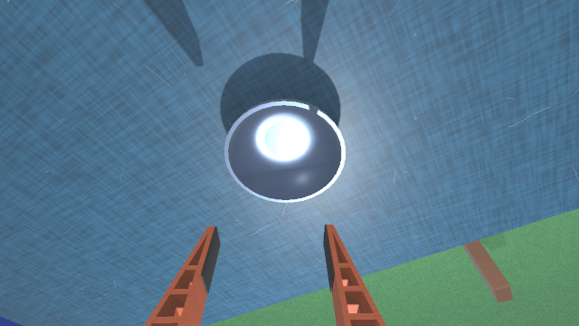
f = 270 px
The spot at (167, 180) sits 26.7 cm from the camera.
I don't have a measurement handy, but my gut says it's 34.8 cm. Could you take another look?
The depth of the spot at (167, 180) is 26.7 cm.
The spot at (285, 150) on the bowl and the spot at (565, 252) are 222.3 cm apart.
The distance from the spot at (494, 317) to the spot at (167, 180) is 273.4 cm.
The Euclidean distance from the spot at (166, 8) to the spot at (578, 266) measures 254.4 cm.
